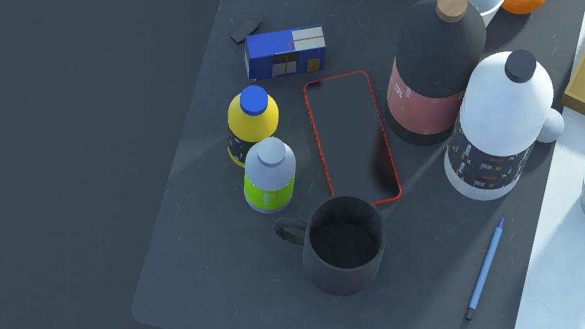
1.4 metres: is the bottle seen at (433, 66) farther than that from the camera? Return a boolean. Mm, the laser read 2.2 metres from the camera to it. True
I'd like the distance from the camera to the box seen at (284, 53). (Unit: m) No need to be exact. 2.4 metres.
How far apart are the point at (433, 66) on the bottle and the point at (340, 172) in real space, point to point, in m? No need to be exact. 0.3 metres.
